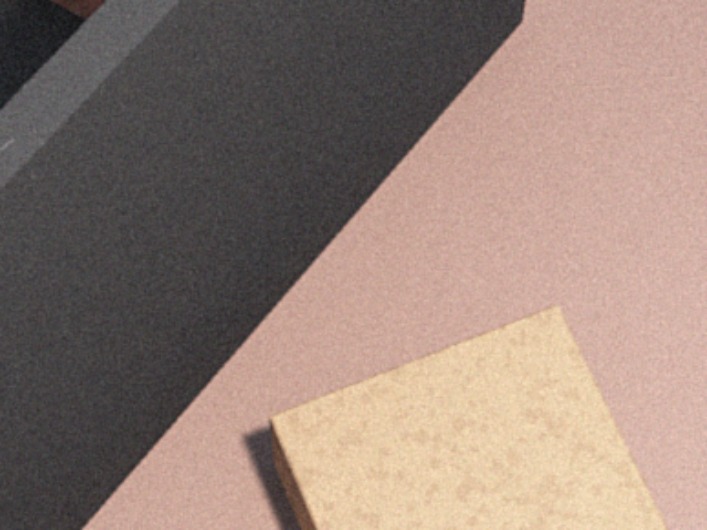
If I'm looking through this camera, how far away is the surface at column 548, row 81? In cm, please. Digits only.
70.2

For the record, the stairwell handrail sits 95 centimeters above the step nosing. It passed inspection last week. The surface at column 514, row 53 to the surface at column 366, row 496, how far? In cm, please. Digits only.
18.7

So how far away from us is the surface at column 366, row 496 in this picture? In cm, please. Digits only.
59.4

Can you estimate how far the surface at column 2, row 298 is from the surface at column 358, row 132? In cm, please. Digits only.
18.1

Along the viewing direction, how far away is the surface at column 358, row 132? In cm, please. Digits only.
63.1

